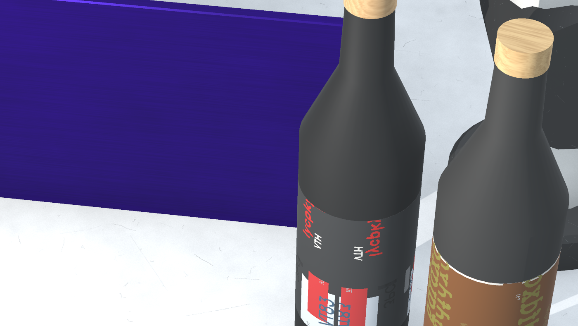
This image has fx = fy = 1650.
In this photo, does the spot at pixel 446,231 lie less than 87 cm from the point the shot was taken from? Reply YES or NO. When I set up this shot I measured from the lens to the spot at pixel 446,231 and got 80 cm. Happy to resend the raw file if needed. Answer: YES
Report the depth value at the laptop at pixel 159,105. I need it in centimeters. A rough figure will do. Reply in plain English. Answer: The depth is 94 cm.
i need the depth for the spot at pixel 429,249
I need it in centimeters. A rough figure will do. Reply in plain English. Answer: 99 cm.
